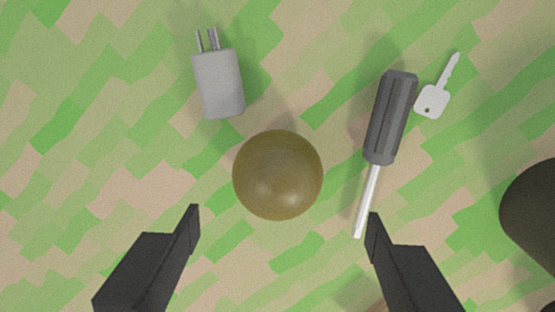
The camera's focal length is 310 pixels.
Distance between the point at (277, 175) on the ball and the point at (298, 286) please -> Between the point at (277, 175) on the ball and the point at (298, 286), the distance is 6.3 inches.
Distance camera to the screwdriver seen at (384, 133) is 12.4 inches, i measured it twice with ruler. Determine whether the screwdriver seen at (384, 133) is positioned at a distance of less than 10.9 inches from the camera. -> No
